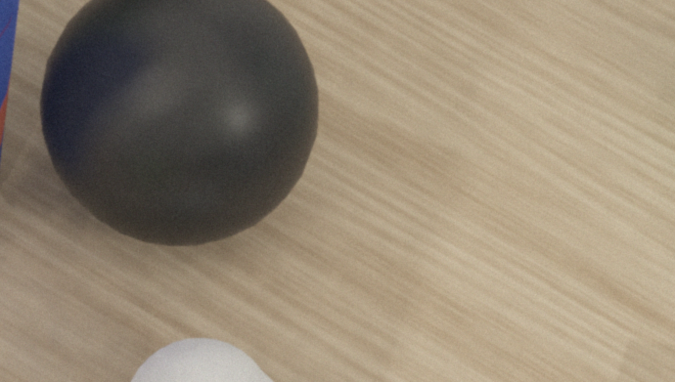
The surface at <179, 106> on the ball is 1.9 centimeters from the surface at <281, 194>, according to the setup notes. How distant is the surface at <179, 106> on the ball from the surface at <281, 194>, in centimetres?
1.9 centimeters

